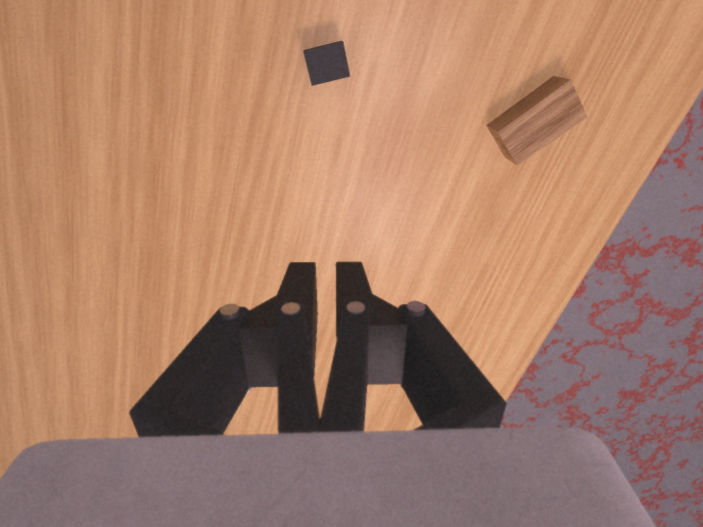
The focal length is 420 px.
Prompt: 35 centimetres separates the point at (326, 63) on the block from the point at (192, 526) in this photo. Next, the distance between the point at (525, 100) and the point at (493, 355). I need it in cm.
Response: about 31 centimetres

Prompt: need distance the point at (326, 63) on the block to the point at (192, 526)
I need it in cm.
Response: 35 centimetres

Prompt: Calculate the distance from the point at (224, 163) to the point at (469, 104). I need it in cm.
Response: about 23 centimetres

